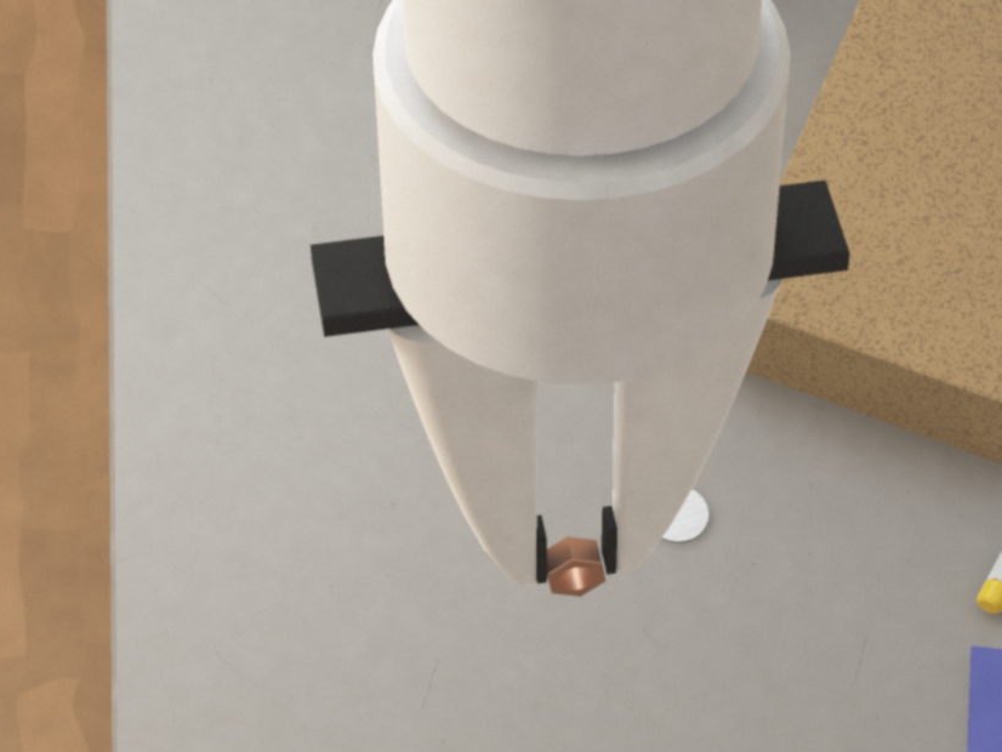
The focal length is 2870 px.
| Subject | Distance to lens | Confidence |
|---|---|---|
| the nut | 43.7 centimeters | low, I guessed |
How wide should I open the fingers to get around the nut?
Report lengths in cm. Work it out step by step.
Depth ≈ 65.3 cm
Edges: (547, 566), (602, 566)
Size in the image = 602 − 547 = 55 px
Physical size = depth × size in the image ÷ focal length = 65.3 × 55 ÷ 2870 = 1.3 cm
